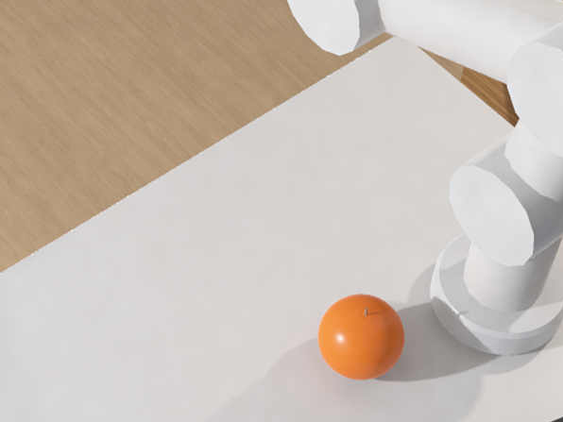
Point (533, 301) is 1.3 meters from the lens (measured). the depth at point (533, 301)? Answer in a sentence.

You said it's 1.3 meters.

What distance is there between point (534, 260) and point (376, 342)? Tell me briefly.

0.15 meters

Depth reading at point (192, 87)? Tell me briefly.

Depth: 2.7 meters.

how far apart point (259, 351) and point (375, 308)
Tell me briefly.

Straight line: 0.12 meters.

